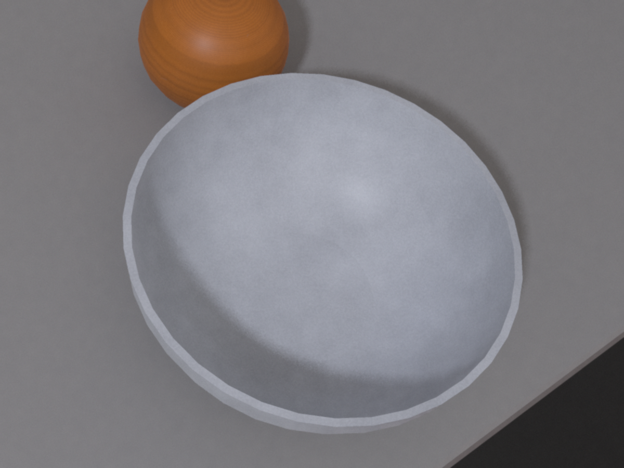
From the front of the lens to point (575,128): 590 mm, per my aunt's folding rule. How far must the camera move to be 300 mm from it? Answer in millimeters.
290 mm.
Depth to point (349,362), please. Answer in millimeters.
~482 mm.
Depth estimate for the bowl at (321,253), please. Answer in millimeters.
~510 mm.
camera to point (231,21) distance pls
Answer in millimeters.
~492 mm.
